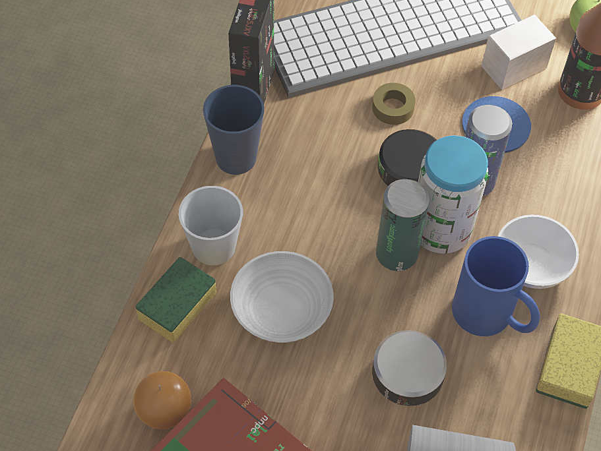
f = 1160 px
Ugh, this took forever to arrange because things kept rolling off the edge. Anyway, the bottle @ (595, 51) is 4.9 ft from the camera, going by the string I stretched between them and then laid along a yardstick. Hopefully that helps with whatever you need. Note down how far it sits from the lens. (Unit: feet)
4.9 ft
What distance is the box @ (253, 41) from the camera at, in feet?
4.7 ft
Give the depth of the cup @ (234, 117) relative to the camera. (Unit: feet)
5 ft
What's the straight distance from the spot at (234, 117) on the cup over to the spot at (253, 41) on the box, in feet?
0.4 ft
